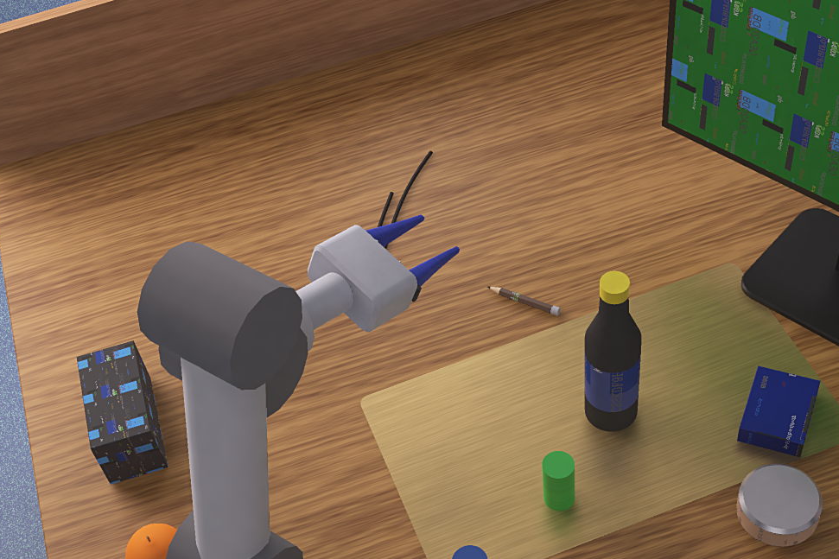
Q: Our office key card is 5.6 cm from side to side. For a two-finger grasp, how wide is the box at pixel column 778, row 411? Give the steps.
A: Distance from the camera ≈ 143.3 cm
Edge pixels: (747, 402), (810, 419)
Span in the image = √((810 − 747)² + (419 − 402)²) = 65 px
Focal length ≈ 1300 px
Actual span = distance from the camera × span in the image / focal length = 143.3 × 65 / 1300 = 7.2 cm
